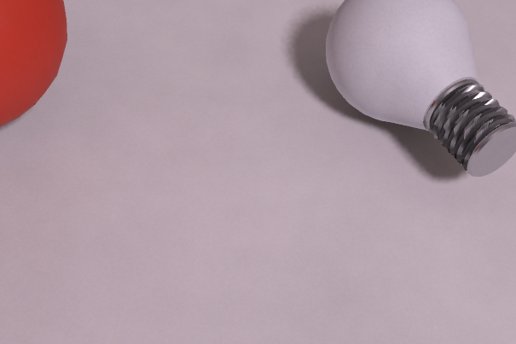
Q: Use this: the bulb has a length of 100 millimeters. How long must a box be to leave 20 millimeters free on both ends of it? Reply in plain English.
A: That would be 140 millimeters.
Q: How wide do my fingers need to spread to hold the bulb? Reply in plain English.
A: The true width of the bulb is 64 millimeters.
